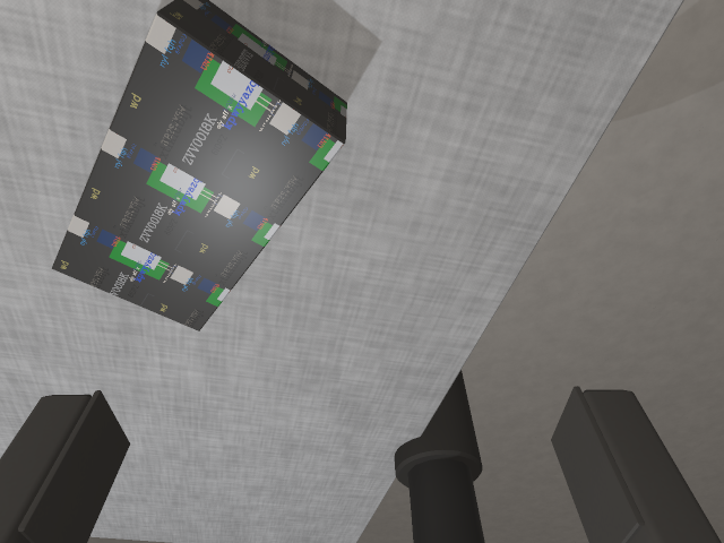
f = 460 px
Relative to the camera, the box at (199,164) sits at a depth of 20.7 cm.
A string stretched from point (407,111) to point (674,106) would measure 122.2 cm.
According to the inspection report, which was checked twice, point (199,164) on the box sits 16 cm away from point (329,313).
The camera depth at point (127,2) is 20.2 cm.
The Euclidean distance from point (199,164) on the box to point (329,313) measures 16 cm.
